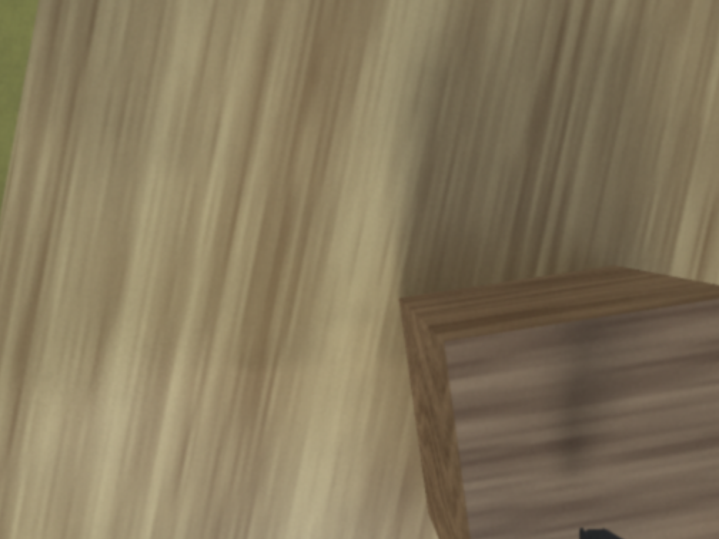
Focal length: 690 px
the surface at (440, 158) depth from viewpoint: 0.18 m.
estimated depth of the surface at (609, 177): 0.18 m.
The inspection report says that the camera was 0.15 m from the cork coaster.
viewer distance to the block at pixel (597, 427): 0.13 m.
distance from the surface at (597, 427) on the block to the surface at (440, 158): 0.08 m.
